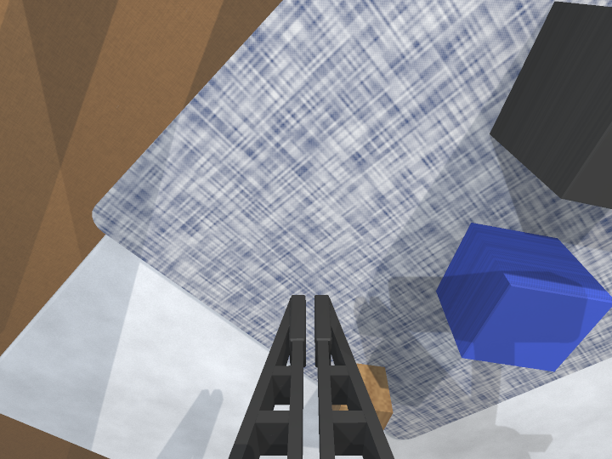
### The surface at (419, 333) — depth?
231 millimeters.

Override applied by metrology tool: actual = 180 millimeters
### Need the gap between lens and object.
180 millimeters.

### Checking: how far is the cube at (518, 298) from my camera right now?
119 millimeters.

